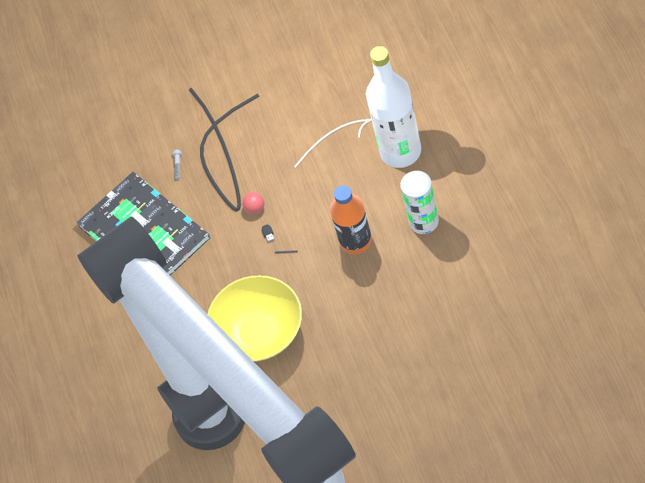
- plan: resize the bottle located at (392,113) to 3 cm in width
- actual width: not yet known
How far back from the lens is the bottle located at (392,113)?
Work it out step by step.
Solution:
Real size ≈ 7.4 cm
Opposite edges: (370, 111), (412, 102)
Apparent size = √((412 - 370)² + (111 - 102)²) = 43 px
Focal length ≈ 1970 px
Distance = focal length × real size / apparent size = 1970 × 7.4 / 43 = 339.0 cm
